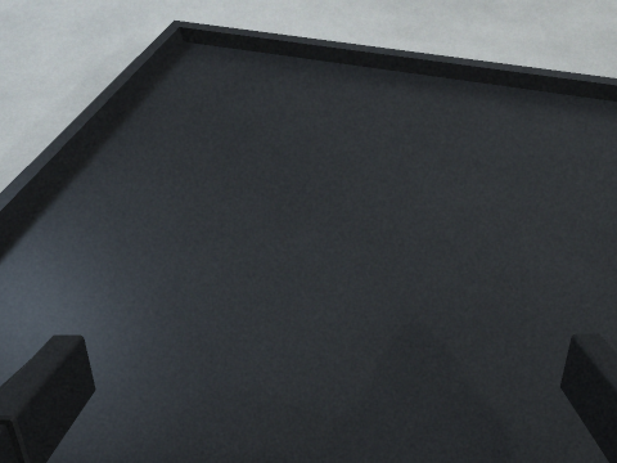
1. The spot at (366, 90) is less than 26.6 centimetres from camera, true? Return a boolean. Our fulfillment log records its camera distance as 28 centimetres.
false
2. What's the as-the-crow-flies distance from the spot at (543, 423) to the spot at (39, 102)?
30.9 centimetres
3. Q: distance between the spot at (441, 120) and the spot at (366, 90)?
5 centimetres
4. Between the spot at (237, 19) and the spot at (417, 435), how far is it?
30.8 centimetres
